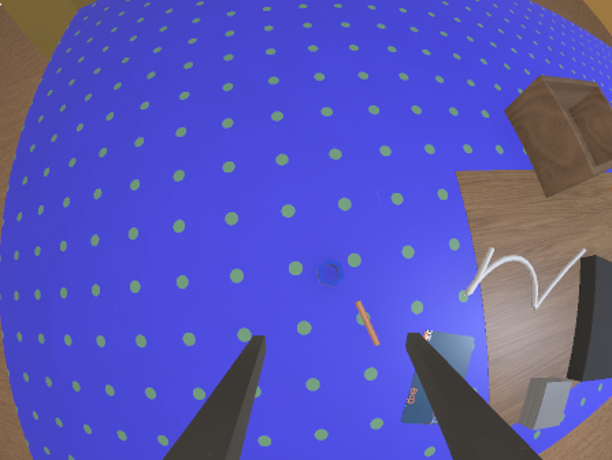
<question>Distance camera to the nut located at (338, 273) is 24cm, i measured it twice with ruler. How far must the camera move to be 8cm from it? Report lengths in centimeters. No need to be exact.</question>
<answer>16cm</answer>
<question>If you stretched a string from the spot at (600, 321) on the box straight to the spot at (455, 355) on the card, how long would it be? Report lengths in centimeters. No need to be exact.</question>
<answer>23cm</answer>
